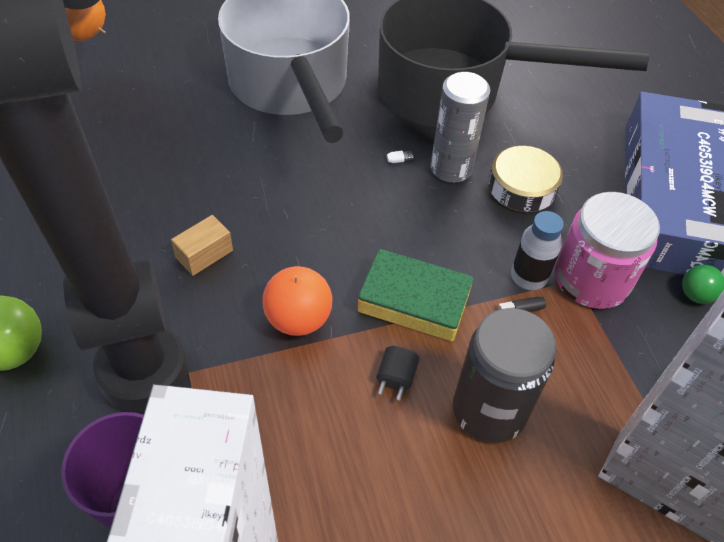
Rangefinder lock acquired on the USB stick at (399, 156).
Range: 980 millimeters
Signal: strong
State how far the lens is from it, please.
According to the information above, 980 millimeters.
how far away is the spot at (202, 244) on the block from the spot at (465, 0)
It comes to 521 millimeters.
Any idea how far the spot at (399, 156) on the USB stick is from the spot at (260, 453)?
569 millimeters
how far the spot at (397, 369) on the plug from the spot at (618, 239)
It comes to 263 millimeters.
